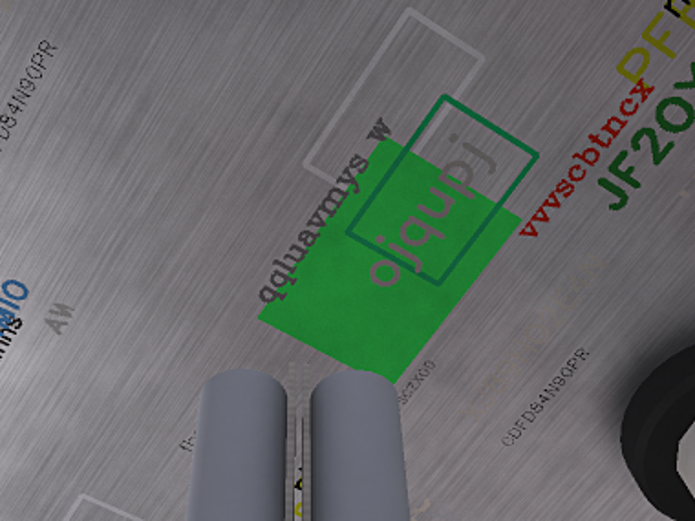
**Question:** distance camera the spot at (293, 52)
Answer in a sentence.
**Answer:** The scene depth at the spot at (293, 52) is 14.4 inches.

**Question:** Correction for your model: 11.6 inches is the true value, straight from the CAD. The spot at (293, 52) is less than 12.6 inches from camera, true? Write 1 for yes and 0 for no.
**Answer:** 1

